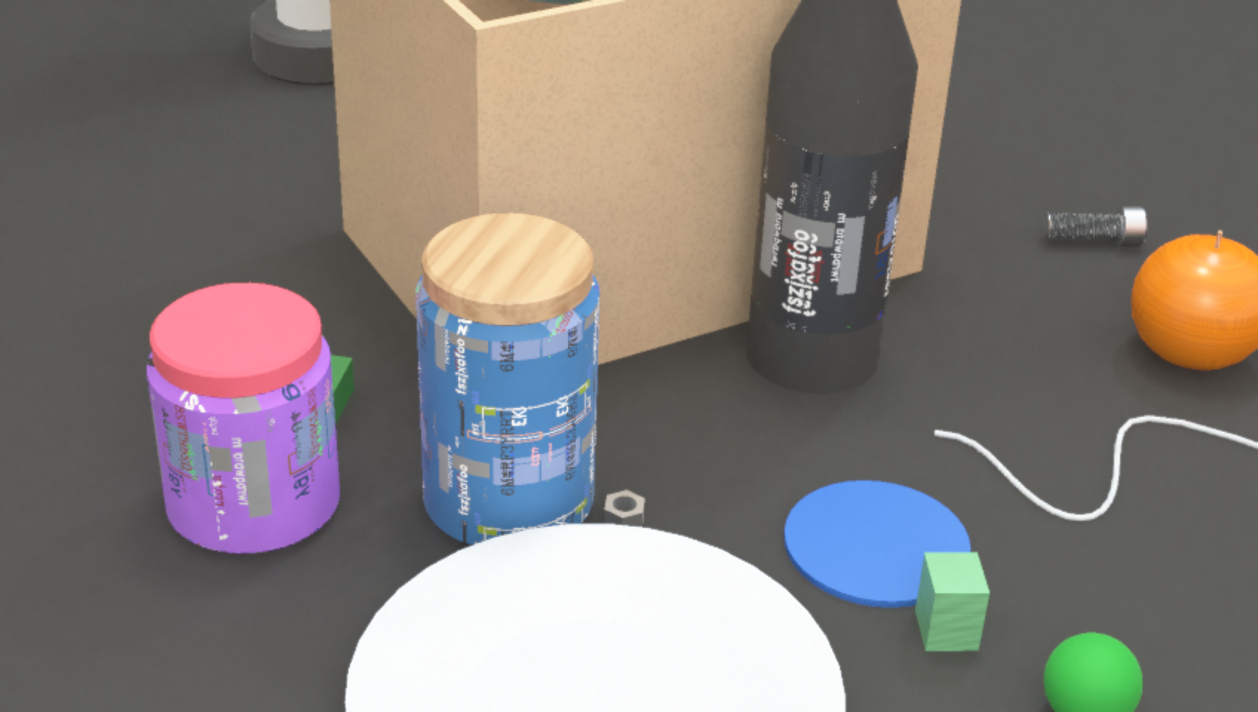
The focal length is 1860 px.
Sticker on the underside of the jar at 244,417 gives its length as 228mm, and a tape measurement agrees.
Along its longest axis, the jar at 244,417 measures 228mm.
